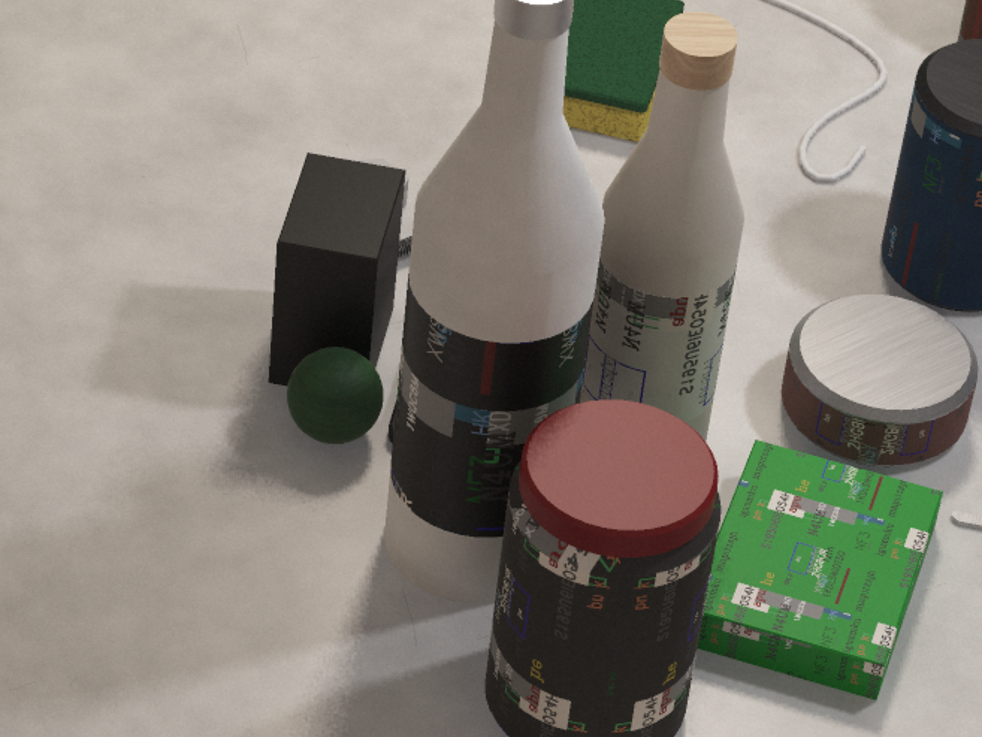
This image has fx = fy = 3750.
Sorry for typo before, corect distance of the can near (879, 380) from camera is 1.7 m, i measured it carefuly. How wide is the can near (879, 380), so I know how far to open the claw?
Approximately 0.08 m.
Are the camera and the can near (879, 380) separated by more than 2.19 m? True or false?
False.
